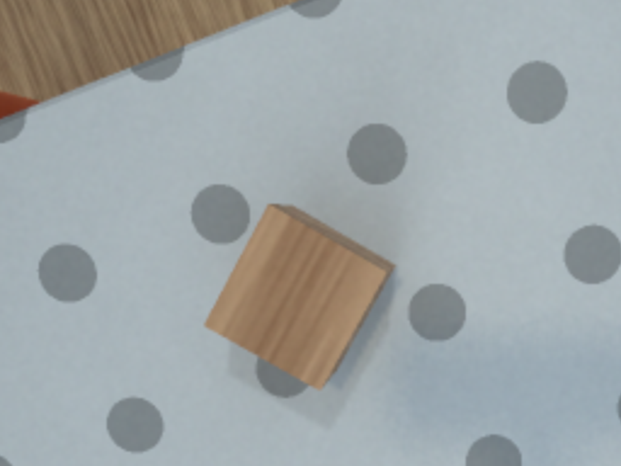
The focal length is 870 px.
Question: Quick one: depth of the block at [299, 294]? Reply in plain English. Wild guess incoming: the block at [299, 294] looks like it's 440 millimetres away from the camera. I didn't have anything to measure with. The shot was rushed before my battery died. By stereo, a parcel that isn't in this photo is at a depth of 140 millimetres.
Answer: Its depth is about 210 millimetres.

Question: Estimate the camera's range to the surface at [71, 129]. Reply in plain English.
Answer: Roughly 249 millimetres from the viewpoint.

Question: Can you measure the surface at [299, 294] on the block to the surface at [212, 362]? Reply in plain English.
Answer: ~47 millimetres

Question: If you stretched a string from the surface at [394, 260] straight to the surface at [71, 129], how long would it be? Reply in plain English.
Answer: Estimated: 91 millimetres.

